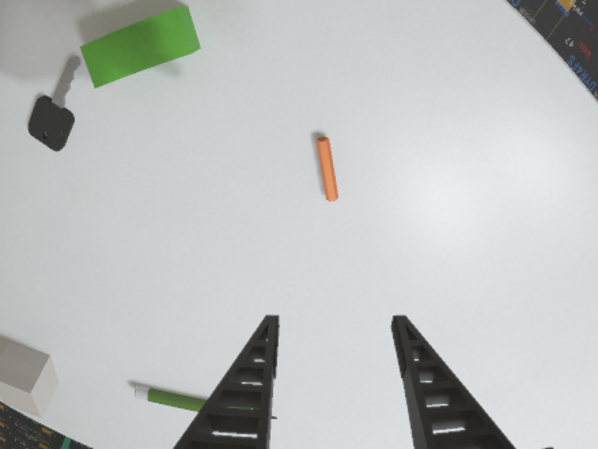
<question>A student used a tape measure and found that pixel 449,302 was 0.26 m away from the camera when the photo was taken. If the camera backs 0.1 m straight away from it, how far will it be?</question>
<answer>It works out to 0.36 m.</answer>
